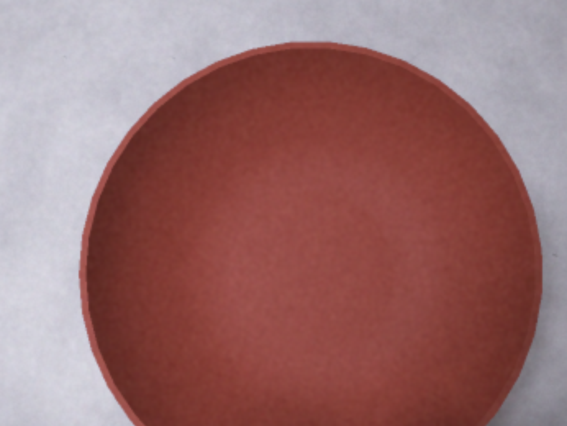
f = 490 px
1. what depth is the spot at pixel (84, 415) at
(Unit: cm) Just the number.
19.9
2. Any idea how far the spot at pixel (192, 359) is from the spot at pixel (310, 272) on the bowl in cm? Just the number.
5.9
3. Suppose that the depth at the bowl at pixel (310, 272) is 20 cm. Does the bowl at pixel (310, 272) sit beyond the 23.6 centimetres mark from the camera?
No.
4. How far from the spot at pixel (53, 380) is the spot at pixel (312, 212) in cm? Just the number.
14.1
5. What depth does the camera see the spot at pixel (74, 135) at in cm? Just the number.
22.8
